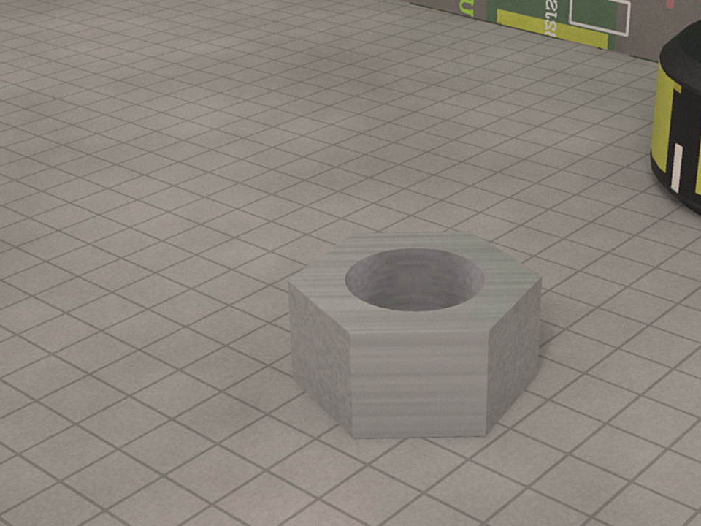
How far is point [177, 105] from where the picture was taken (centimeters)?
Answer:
about 36.2cm
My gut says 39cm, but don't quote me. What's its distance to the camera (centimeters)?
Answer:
about 36.2cm
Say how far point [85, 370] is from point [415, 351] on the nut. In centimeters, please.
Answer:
about 6.7cm
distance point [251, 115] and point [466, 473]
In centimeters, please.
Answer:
about 18.3cm
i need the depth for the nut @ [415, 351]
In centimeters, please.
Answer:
about 19.5cm
